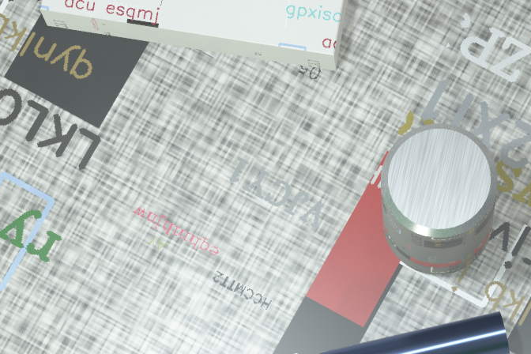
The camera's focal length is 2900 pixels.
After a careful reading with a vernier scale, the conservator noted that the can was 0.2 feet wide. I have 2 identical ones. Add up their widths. 0.4 feet.
